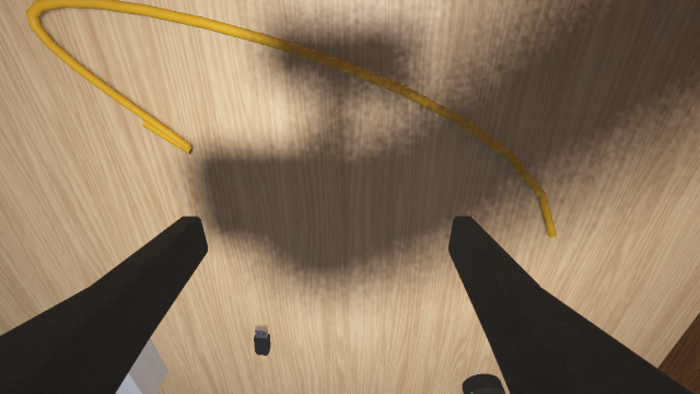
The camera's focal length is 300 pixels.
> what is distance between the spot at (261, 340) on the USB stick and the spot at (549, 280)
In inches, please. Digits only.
11.2
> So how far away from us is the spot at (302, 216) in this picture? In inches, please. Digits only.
9.8
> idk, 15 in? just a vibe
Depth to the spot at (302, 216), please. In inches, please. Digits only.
9.8
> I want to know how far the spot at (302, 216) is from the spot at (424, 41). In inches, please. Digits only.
6.1
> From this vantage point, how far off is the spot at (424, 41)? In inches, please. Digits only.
7.4
